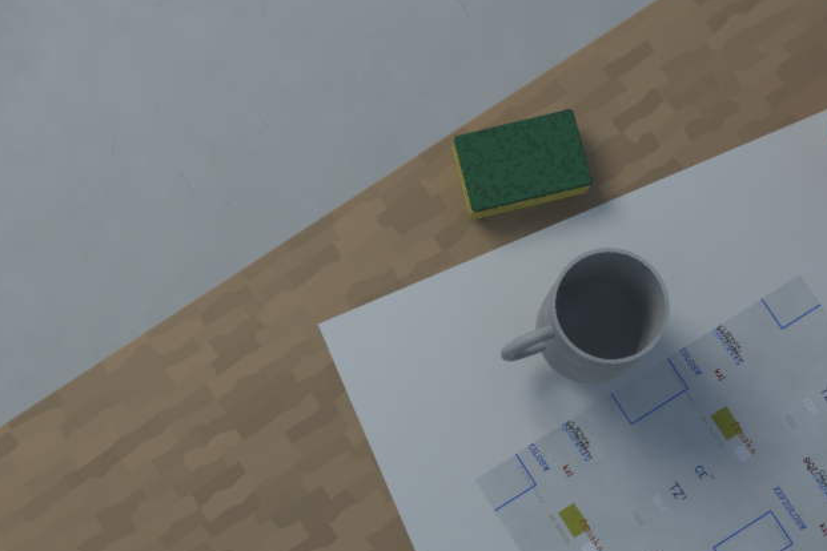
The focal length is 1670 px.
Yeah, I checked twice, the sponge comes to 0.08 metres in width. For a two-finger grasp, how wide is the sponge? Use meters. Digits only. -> 0.08
